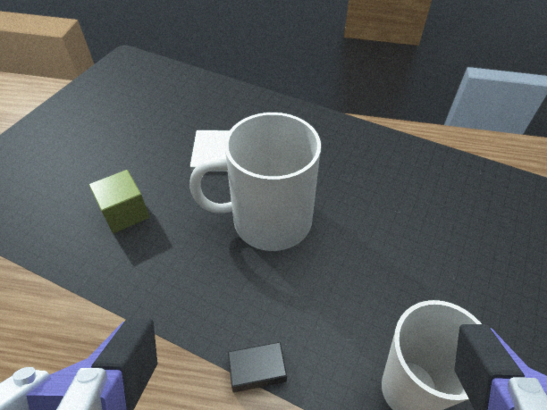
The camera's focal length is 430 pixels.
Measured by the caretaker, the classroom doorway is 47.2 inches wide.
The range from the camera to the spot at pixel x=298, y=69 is 86.2 inches.
